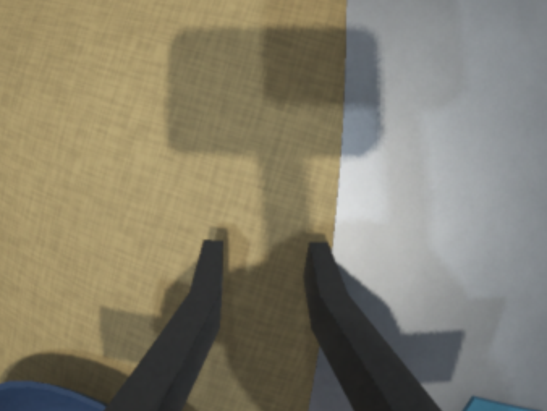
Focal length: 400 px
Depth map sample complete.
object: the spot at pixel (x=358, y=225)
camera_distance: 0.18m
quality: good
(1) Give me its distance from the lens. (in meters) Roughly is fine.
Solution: 0.18m
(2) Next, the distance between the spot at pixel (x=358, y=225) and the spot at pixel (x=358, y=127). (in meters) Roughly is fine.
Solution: 0.04m
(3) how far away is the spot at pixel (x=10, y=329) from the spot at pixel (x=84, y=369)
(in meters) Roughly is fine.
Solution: 0.05m
